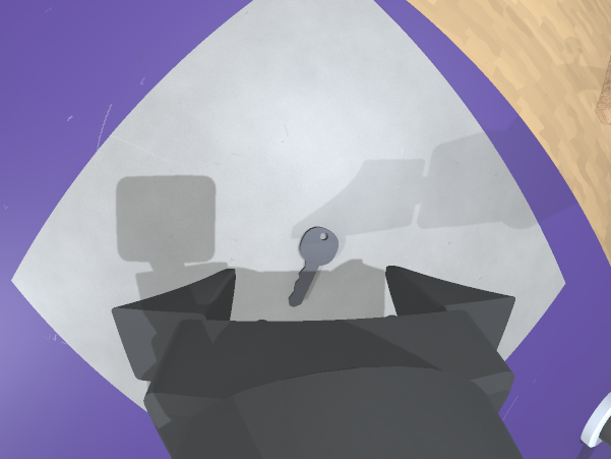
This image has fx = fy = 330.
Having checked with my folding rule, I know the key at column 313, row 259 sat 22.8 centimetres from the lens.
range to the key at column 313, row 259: 22.8 centimetres
